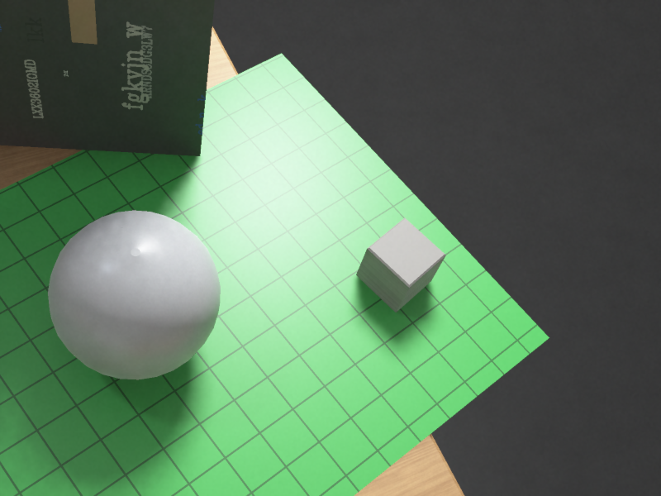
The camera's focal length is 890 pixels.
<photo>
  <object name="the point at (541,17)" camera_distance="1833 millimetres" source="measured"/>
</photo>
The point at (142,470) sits 353 millimetres from the camera.
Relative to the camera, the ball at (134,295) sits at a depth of 322 millimetres.
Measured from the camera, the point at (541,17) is 1833 millimetres away.
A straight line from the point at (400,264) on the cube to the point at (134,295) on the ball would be 125 millimetres long.
